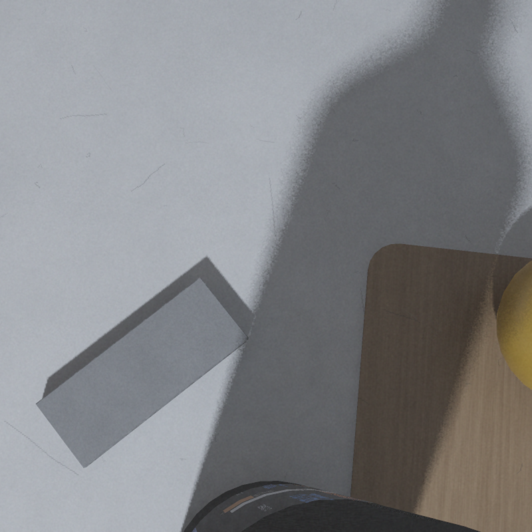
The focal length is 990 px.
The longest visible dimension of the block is 3.4 inches.
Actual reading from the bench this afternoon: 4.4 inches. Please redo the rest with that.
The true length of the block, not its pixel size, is 4.4 inches.
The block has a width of 1.7 inches.
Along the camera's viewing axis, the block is 20.9 inches out.
